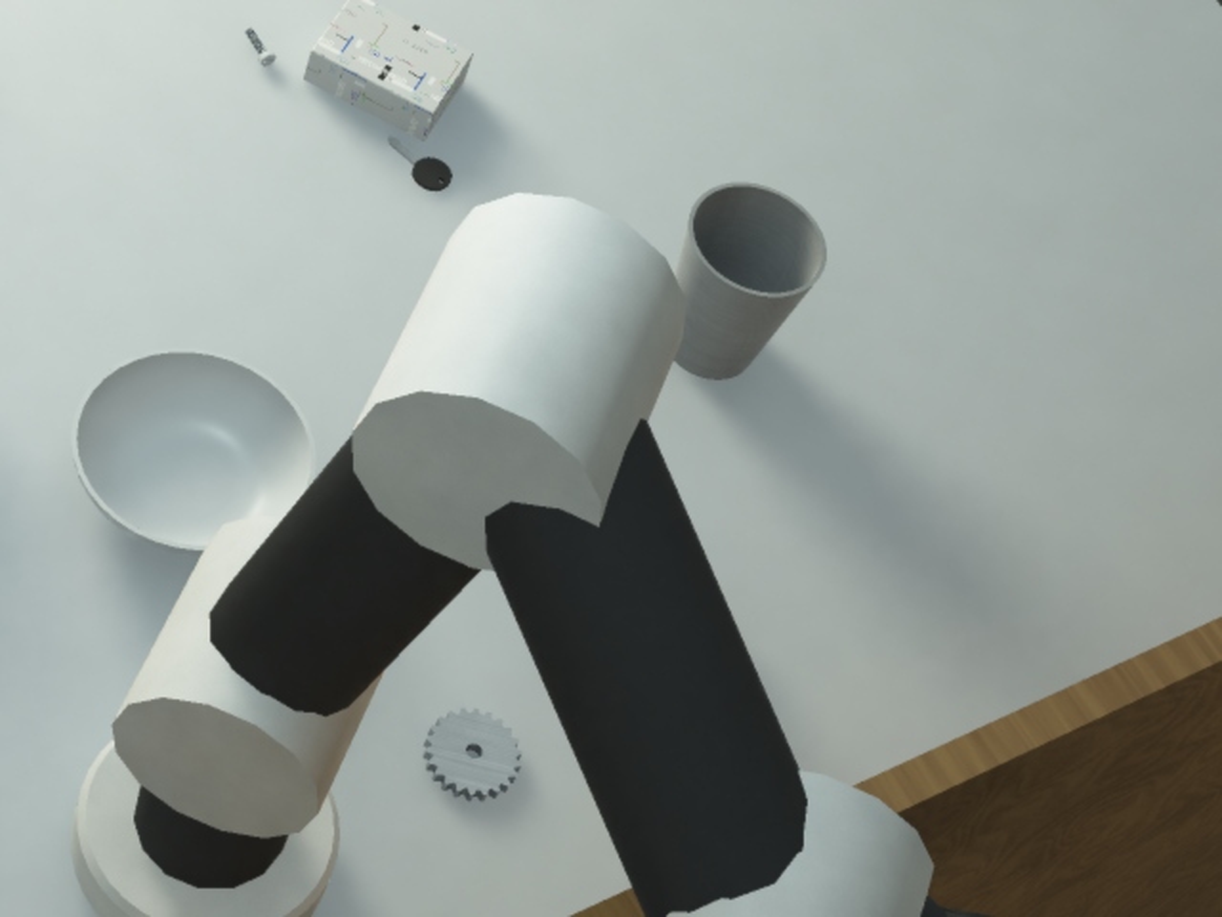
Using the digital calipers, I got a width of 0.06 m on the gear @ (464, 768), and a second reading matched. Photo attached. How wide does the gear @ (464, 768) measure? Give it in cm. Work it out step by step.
Physical span = 6.0 cm (given)
No estimate is needed, so the answer is 6.0 cm.
